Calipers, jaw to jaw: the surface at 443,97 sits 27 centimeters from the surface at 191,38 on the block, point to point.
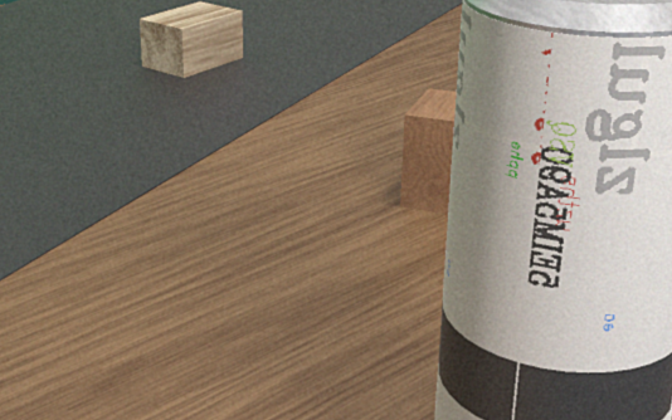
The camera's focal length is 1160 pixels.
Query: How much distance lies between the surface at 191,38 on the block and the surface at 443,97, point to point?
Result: 27 centimeters
